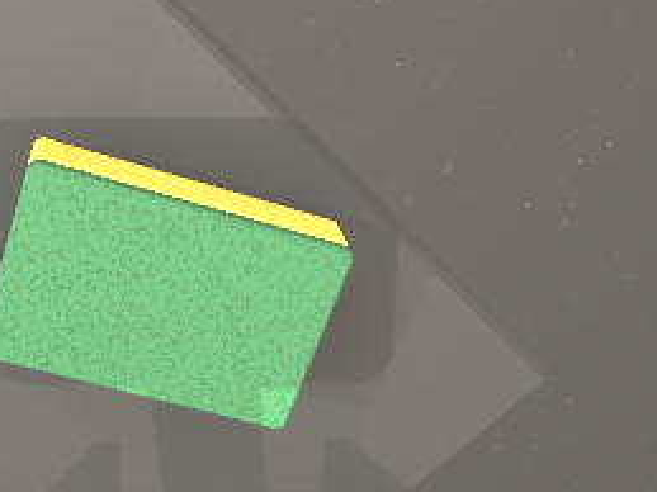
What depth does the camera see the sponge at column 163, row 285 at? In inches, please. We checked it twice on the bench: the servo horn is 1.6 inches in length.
around 11.1 inches
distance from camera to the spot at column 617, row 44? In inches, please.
around 40.3 inches
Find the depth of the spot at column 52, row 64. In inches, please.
around 10.9 inches
